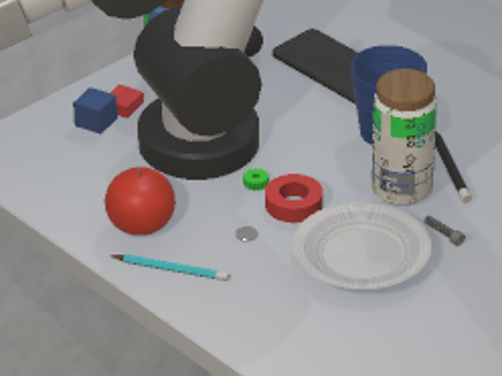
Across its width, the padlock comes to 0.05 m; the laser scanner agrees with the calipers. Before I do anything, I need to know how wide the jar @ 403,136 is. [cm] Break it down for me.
Depth ≈ 243.2 cm
Opposite edges: (373, 137), (434, 137)
Span in pixels = 434 - 373 = 61 px
Focal length ≈ 2300 px
Actual span = depth × span in pixels / focal length = 243.2 × 61 / 2300 = 6.5 cm
